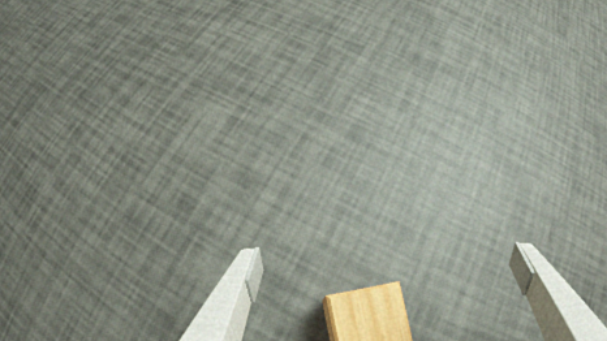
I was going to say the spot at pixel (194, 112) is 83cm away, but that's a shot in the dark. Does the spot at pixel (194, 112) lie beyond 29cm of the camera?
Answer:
Nope
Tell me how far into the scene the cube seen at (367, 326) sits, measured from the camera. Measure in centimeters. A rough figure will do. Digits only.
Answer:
12
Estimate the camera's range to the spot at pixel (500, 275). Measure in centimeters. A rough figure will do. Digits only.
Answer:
16
